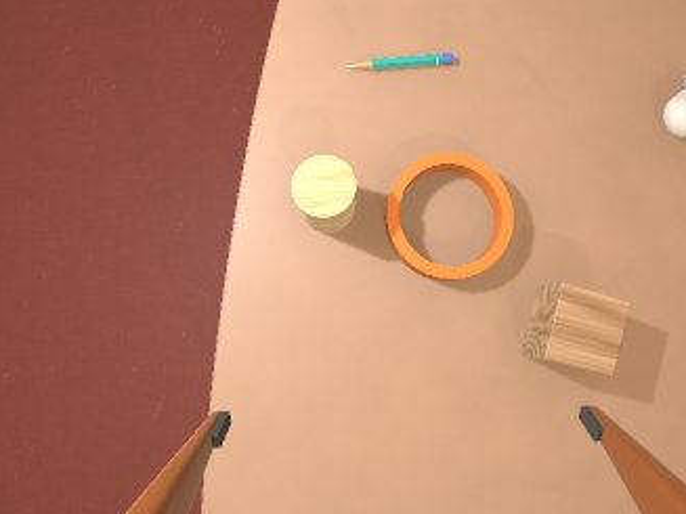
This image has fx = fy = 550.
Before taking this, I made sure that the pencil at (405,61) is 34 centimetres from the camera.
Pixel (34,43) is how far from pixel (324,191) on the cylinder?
100.6 centimetres

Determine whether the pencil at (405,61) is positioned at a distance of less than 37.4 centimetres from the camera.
Yes

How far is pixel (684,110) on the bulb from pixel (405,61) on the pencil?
19.1 centimetres

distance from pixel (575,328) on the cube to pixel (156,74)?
89.7 centimetres

